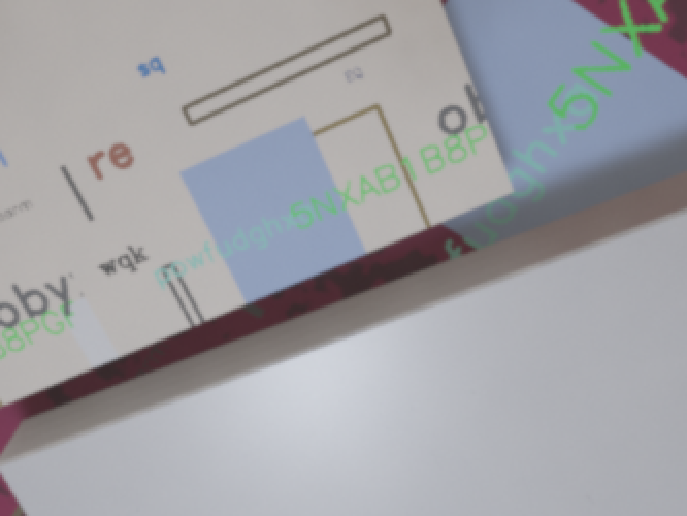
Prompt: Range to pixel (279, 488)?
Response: That's 0.212 m.

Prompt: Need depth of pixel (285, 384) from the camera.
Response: Somewhere near 0.202 m.

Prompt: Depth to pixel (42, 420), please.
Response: That's 0.223 m.

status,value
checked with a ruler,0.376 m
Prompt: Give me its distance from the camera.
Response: 0.376 m from the camera.

